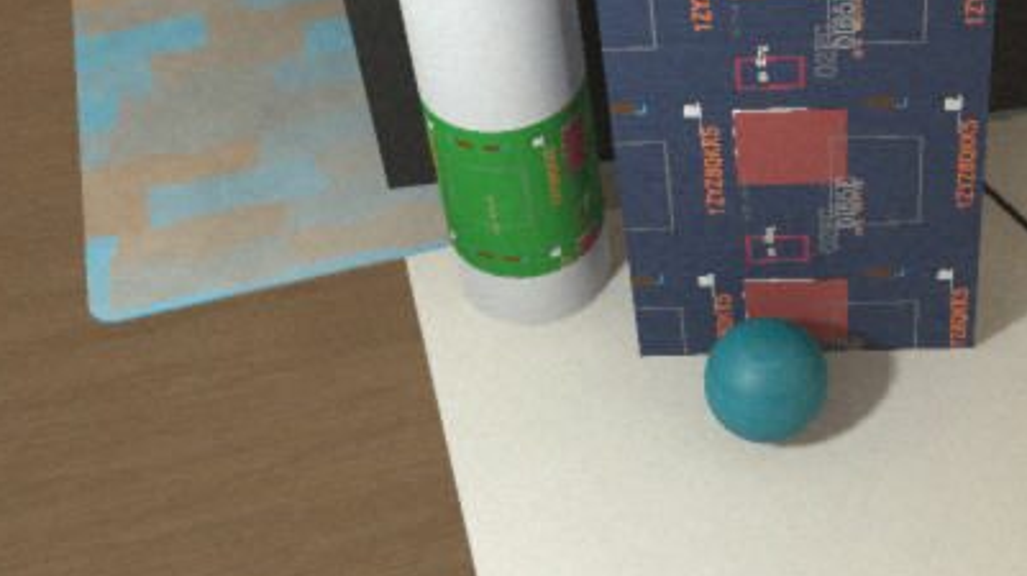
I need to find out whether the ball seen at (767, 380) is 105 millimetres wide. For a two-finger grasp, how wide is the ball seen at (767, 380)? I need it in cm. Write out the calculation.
Depth ≈ 105.5 cm
Edge pixels: (705, 380), (828, 380)
Span in the image = 828 - 705 = 123 px
Focal length ≈ 2030 px
Real span = depth · span in the image / focal length = 105.5 · 123 / 2030 = 6.4 cm
